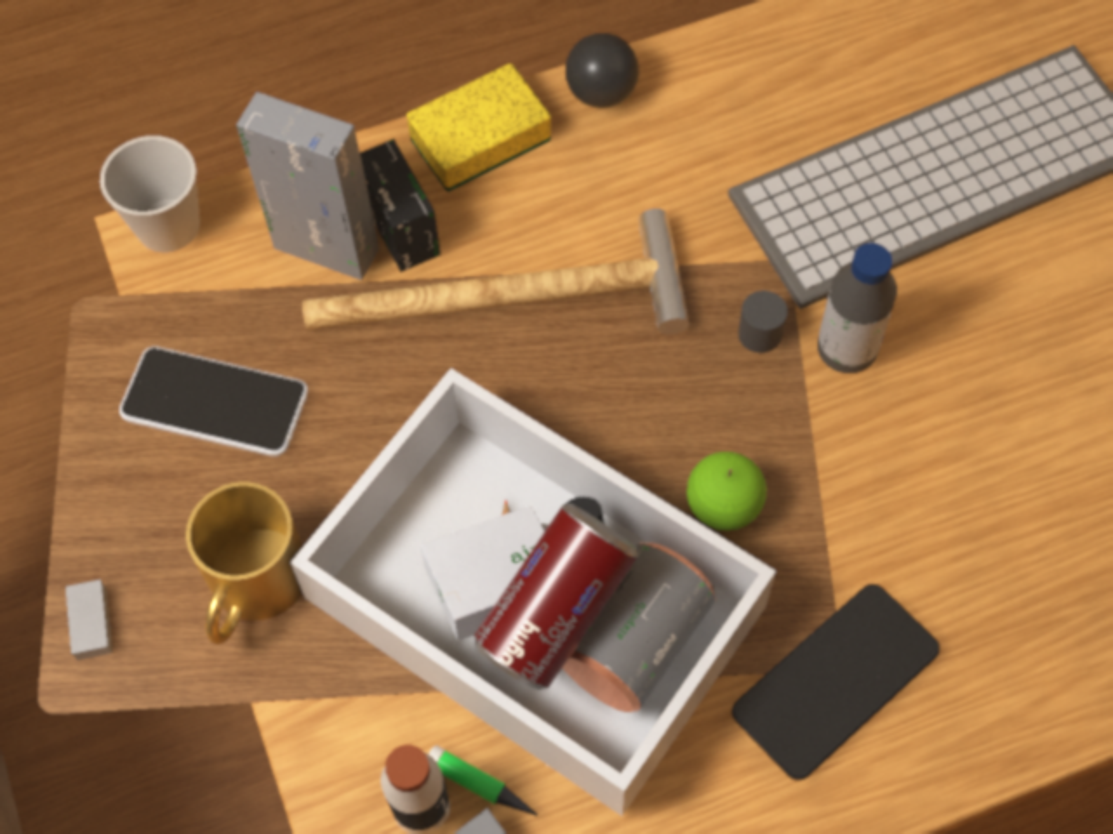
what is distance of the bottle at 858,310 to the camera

4.4 ft

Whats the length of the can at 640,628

0.4 ft

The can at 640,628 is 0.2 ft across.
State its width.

0.2 ft

